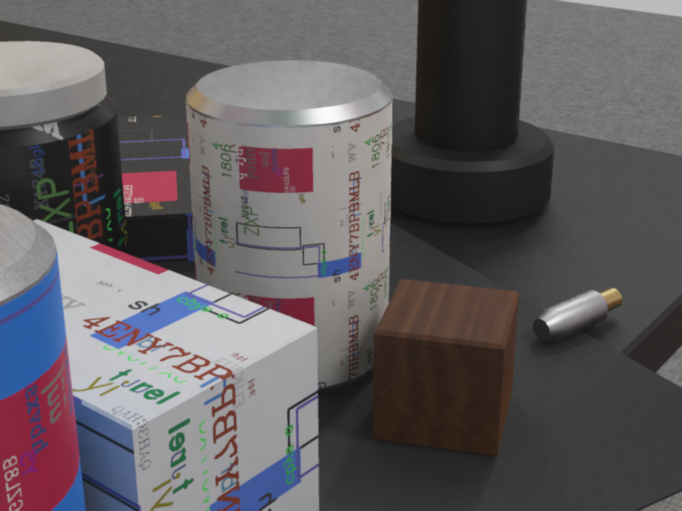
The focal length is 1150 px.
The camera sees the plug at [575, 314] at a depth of 46.3 centimetres.
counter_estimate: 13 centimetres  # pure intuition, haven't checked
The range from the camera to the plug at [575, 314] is 46.3 centimetres.
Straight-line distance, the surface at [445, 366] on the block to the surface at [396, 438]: 3.4 centimetres.
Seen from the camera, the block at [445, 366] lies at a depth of 38 centimetres.
